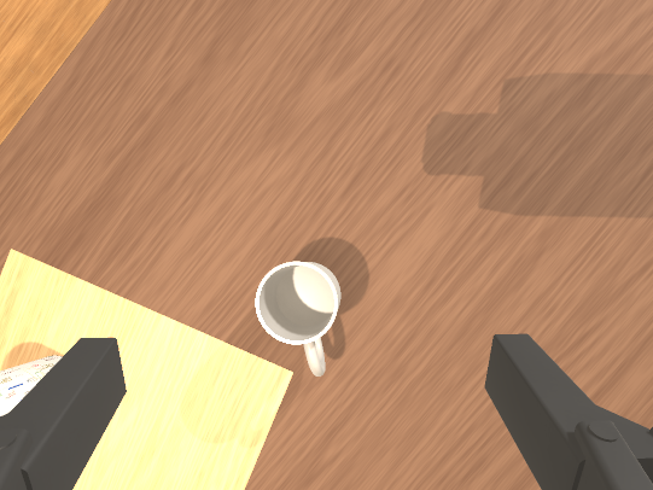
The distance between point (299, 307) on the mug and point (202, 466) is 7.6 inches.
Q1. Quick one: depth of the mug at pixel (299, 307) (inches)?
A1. 18.6

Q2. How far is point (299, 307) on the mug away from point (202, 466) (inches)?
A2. 7.6

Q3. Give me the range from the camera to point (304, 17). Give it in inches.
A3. 19.2

